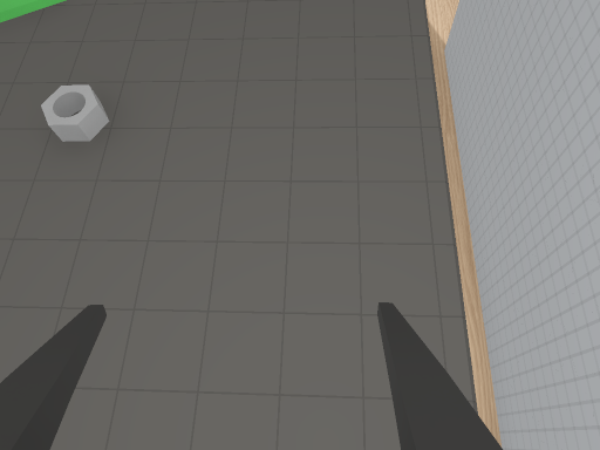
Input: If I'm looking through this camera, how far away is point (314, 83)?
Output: 239 mm
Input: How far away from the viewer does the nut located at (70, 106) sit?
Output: 235 mm
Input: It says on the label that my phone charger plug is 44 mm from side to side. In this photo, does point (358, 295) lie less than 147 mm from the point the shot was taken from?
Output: No
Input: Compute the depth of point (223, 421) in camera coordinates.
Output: 168 mm
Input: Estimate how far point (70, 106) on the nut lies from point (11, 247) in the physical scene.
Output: 80 mm
